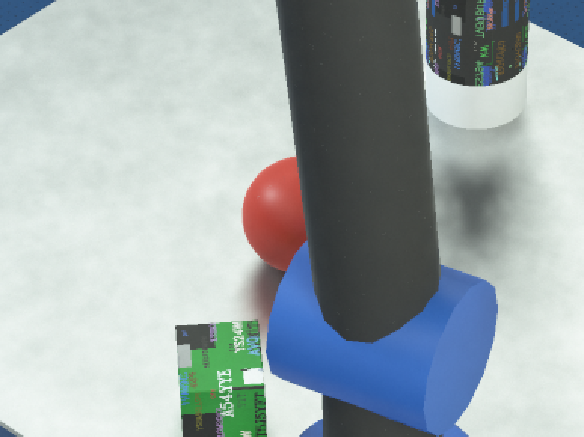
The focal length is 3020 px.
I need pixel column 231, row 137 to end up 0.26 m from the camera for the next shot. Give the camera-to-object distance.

2.25 m.

